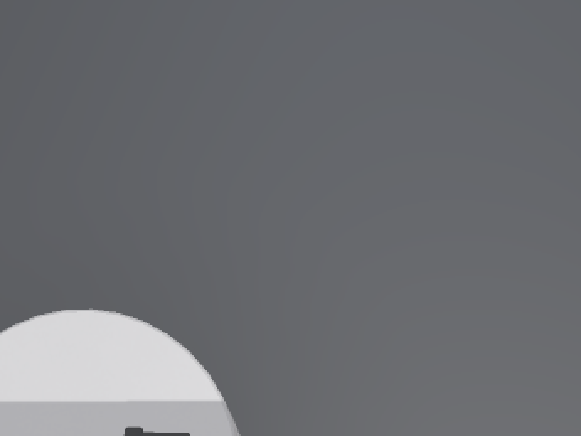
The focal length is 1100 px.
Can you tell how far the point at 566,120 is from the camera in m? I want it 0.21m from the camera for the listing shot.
0.236 meters
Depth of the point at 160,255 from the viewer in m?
0.228 meters
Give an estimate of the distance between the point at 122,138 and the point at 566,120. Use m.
0.094 meters
